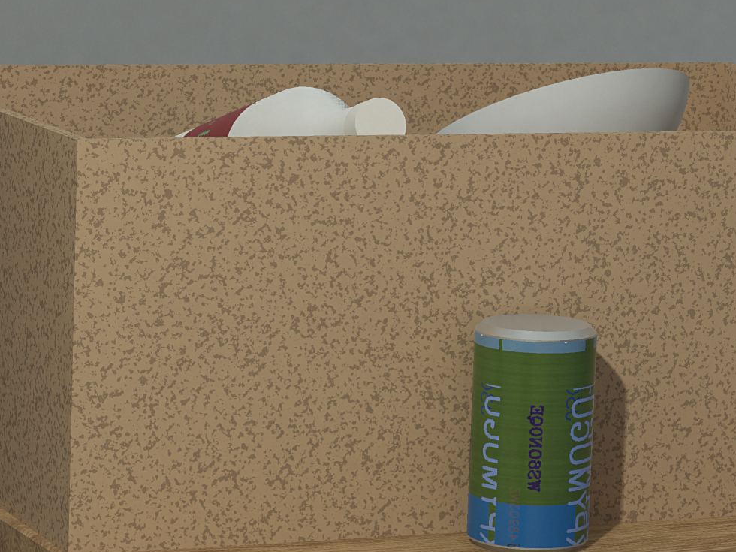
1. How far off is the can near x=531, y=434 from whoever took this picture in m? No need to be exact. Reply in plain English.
I'd say 1.9 meters.
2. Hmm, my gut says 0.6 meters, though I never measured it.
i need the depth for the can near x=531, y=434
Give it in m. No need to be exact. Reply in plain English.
Depth: 1.9 meters.
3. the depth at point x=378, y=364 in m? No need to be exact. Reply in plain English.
That's 1.9 meters.
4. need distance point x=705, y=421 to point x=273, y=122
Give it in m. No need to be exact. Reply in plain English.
My estimate is 0.3 meters.
